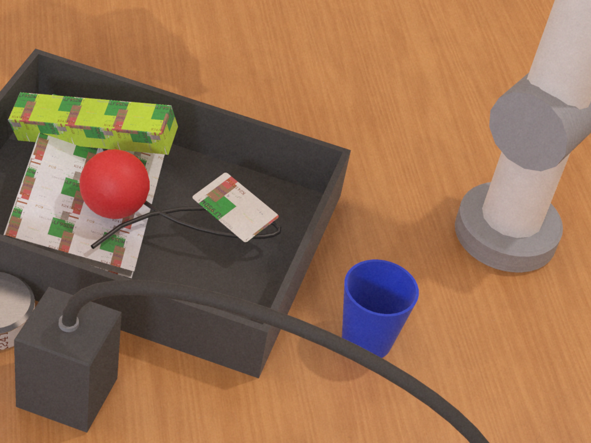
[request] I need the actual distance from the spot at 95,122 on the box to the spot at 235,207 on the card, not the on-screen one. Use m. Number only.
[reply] 0.18
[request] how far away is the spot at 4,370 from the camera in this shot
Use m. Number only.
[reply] 1.28
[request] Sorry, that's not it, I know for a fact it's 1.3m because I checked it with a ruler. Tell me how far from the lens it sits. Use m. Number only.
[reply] 1.3
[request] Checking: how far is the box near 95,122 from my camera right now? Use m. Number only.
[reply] 1.44
